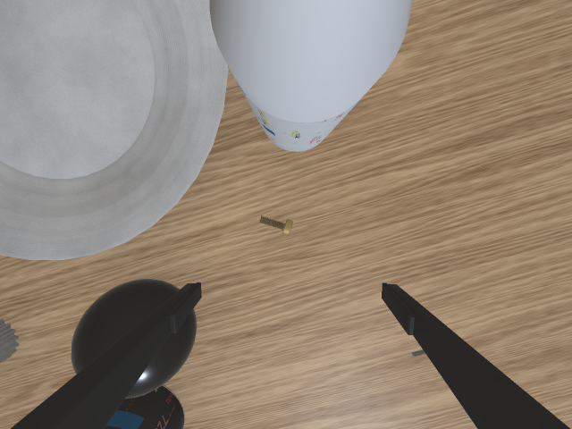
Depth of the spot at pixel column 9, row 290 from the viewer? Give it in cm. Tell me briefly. The spot at pixel column 9, row 290 sits about 19.2 centimetres away.
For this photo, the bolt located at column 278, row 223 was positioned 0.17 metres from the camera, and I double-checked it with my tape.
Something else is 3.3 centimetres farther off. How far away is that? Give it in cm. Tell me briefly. It works out to 20.3 centimetres.
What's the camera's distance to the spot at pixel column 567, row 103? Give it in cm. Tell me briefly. Depth: 16.4 centimetres.
